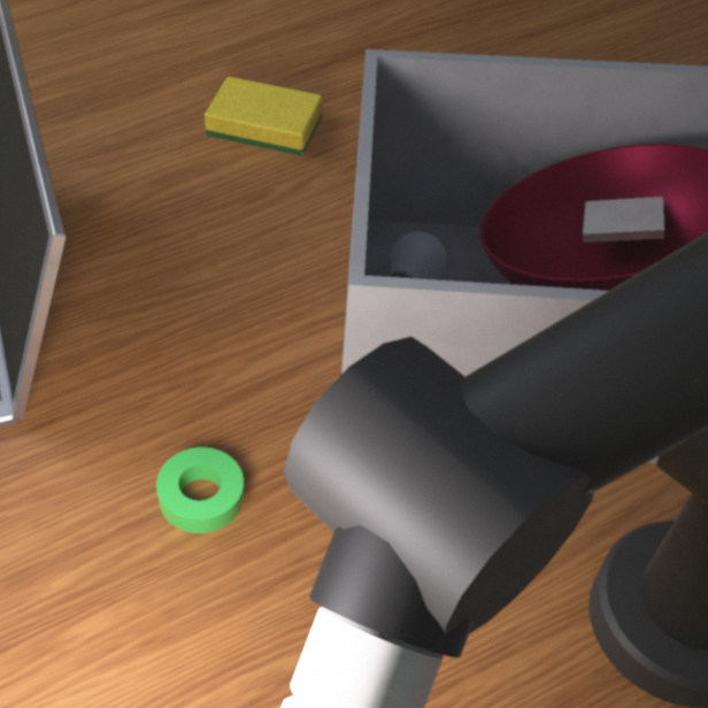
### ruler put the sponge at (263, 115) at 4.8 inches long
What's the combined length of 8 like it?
38.4 inches.

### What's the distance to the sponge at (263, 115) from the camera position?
45.1 inches.

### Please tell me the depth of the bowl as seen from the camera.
38.7 inches.

